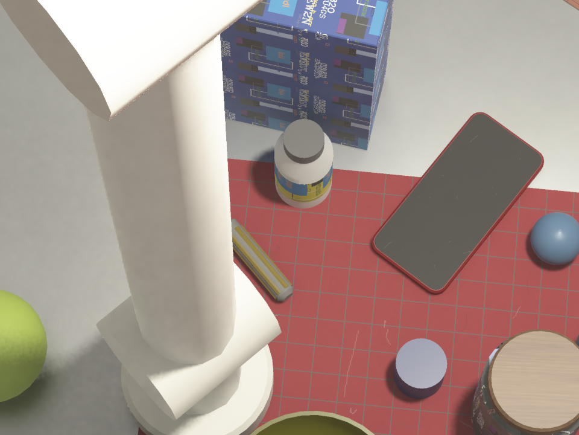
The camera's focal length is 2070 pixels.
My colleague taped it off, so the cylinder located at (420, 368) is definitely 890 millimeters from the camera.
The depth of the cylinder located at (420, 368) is 890 millimeters.
